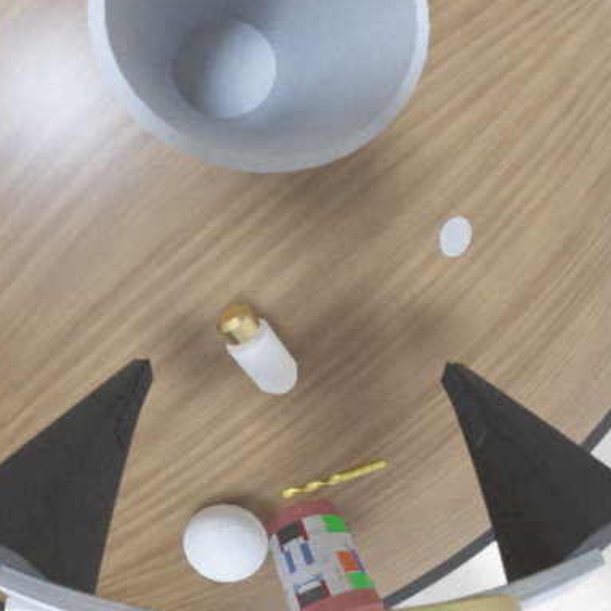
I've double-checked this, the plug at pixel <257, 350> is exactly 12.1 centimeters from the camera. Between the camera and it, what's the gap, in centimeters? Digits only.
12.1

